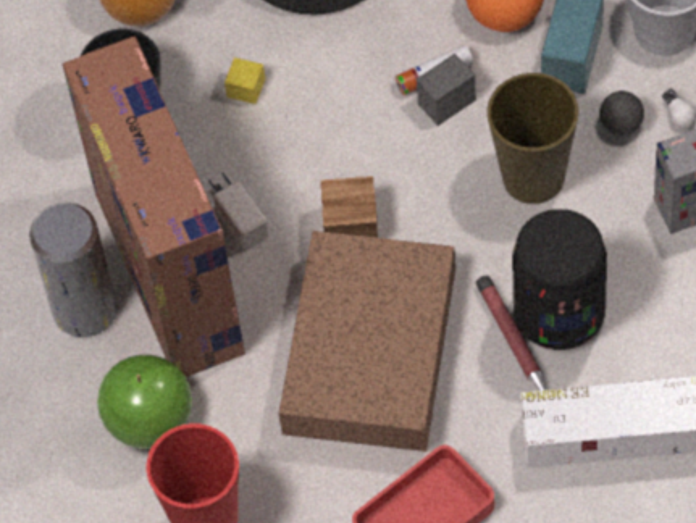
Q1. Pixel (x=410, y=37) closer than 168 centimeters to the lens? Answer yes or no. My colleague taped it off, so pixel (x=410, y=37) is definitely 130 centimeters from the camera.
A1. yes

